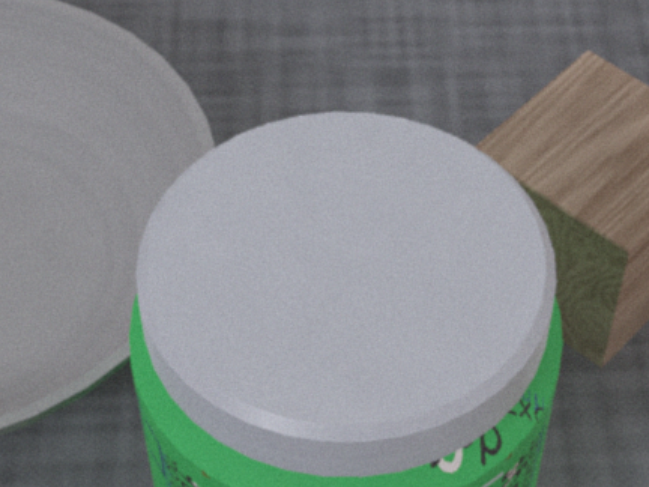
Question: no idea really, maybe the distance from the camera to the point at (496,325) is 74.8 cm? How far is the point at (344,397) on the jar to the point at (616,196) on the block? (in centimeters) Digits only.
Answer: 12.9

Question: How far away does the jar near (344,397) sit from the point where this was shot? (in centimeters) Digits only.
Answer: 24.9

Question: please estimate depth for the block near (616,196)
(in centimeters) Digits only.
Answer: 35.5

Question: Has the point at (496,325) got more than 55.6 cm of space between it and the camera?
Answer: No

